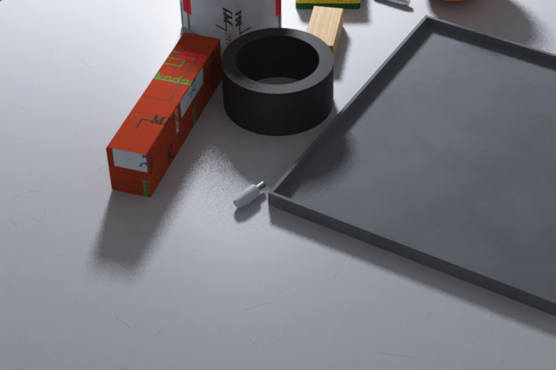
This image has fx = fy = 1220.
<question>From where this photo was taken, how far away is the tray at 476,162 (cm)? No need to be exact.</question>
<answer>The camera is 107 centimetres from the tray at 476,162.</answer>
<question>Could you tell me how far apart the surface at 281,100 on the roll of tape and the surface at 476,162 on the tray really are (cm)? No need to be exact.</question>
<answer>approx 18 centimetres</answer>
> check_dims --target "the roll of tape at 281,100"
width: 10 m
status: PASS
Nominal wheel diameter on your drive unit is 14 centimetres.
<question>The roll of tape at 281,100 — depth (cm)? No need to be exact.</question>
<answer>I'd say 108 centimetres.</answer>
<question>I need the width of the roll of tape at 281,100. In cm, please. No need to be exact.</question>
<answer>Roughly 10 centimetres. The 10 m figure must have the wrong number or unit.</answer>
